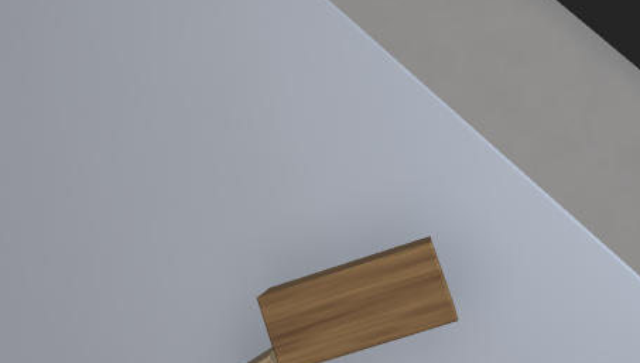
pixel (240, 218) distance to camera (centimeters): 43
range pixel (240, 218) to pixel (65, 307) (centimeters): 11.9
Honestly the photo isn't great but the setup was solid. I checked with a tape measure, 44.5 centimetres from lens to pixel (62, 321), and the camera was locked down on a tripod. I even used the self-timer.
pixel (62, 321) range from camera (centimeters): 44.5
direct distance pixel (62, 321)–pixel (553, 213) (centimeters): 28.9
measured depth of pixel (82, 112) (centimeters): 44.2
